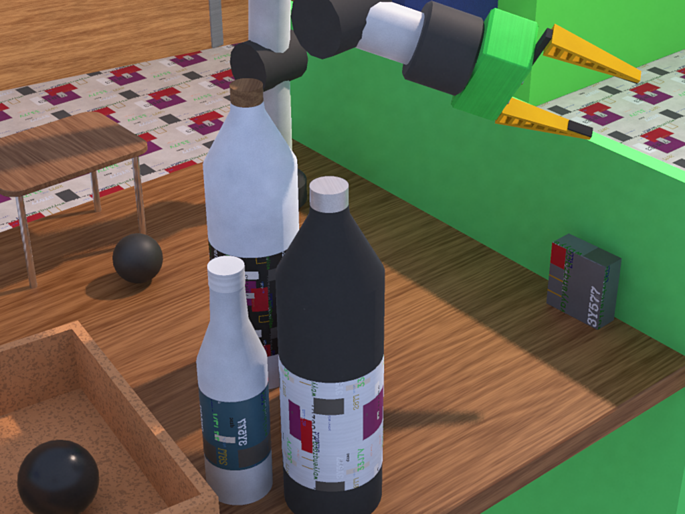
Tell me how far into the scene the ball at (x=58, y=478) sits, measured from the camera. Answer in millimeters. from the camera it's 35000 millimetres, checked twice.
35000 millimetres can't be right. It looks like about 1038 millimetres.
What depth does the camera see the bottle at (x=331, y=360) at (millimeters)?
982 millimetres
